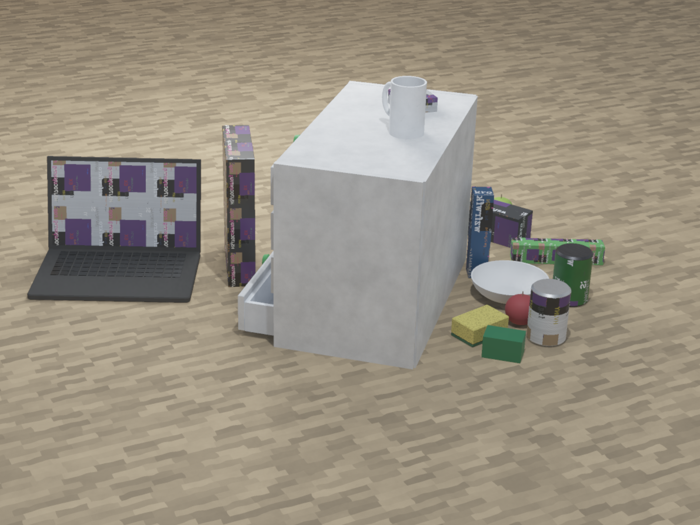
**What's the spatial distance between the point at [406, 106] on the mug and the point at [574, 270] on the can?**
1.6 feet.

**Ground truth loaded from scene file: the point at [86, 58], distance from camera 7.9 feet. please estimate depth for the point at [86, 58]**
7.9 feet.

